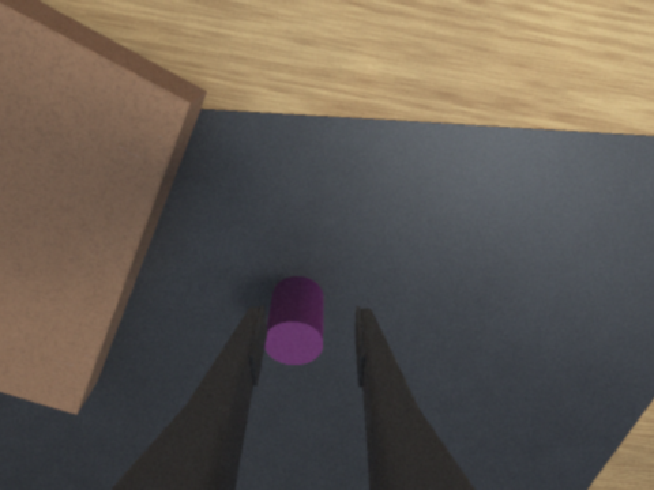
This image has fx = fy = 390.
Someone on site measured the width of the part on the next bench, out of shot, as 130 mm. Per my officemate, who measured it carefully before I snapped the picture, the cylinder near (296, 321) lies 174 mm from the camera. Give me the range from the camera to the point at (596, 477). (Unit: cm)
It's 30 centimetres away.
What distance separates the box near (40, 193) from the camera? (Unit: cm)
The depth is 15.4 centimetres.
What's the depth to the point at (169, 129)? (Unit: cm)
Depth: 14.1 centimetres.
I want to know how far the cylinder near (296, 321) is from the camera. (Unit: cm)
From what you told me, 17.4 centimetres.
